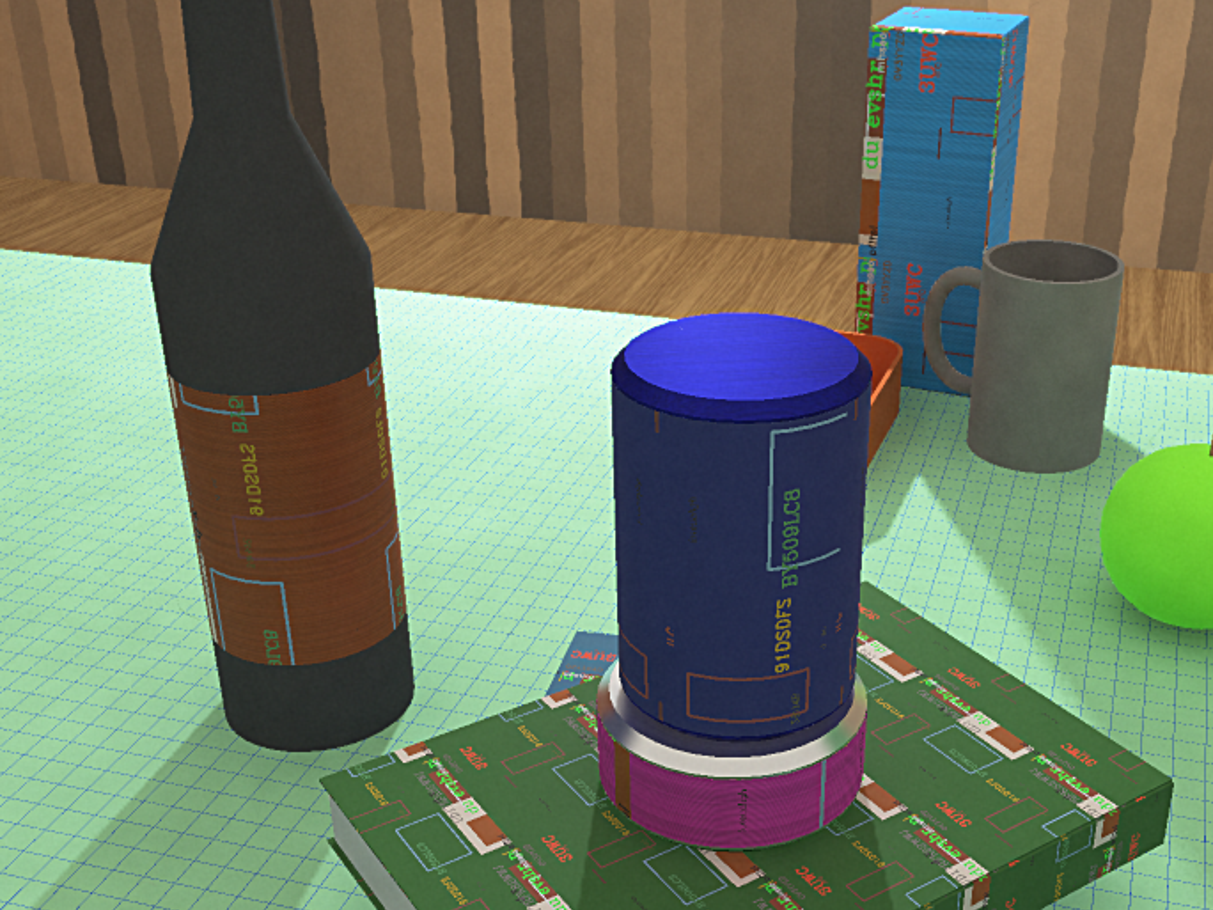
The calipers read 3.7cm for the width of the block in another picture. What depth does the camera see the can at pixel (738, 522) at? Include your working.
Real size ≈ 7.0 cm
Edges: (616, 527), (862, 527)
Size in pixels = 862 - 616 = 246 px
Focal length ≈ 1570 px
Depth = focal length × real size / size in pixels = 1570 × 7.0 / 246 = 44.7 cm
